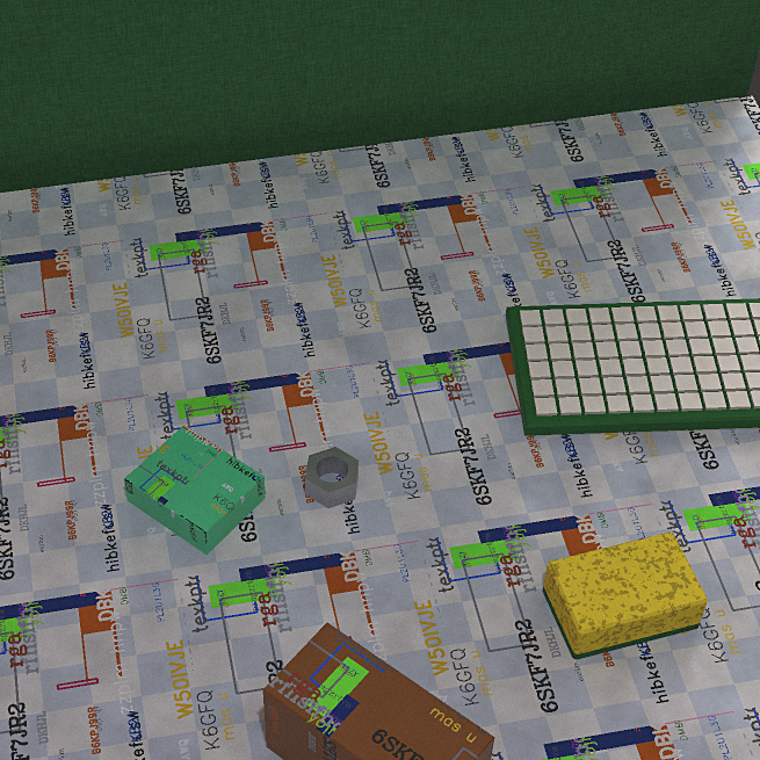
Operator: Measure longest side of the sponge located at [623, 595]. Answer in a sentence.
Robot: Along its longest axis, the sponge located at [623, 595] measures 10.2 cm.
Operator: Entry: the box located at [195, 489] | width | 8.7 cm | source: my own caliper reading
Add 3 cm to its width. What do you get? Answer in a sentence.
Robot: It works out to 11.7 cm.
